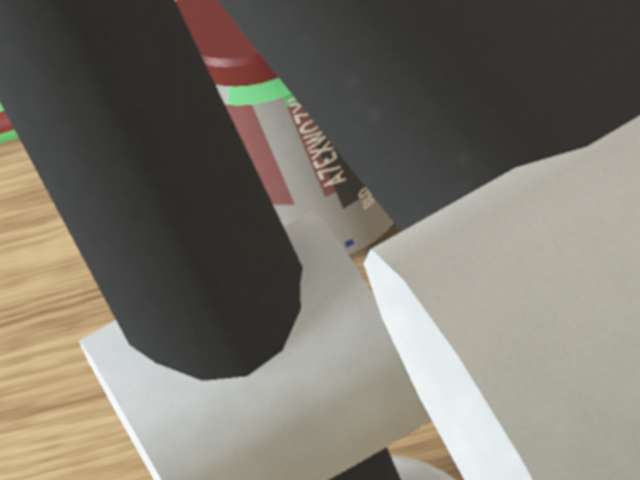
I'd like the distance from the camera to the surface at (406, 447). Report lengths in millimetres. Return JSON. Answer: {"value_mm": 1176}
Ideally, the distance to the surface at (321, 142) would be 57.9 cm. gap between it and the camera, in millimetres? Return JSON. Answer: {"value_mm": 1193}
